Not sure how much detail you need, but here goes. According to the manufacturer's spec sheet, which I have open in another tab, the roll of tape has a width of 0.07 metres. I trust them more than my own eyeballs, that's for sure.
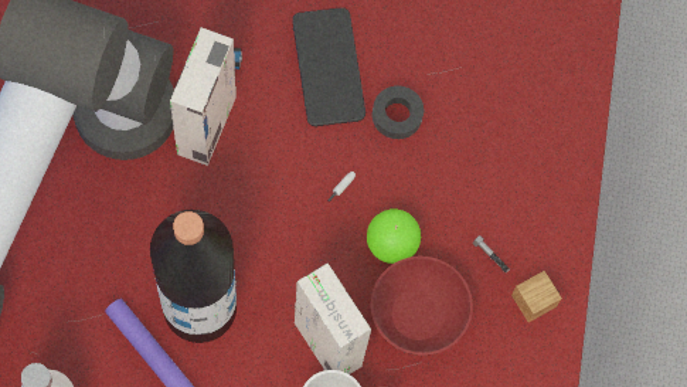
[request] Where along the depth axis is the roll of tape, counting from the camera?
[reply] 2.33 metres
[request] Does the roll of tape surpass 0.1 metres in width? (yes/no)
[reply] No
